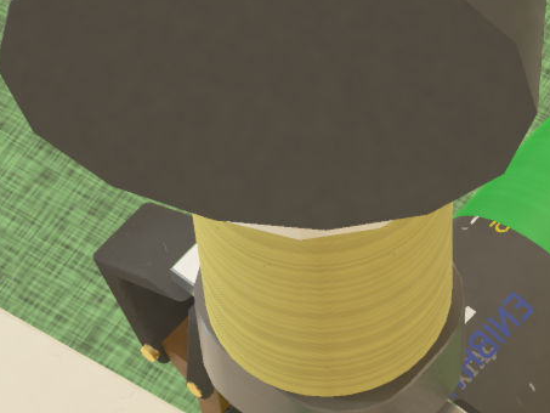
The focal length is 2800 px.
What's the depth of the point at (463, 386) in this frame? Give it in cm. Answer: Maybe 67.9 cm.
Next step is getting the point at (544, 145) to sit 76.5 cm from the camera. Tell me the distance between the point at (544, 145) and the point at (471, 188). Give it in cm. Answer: About 25.2 cm apart.
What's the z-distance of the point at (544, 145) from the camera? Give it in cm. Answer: Roughly 71.9 cm.
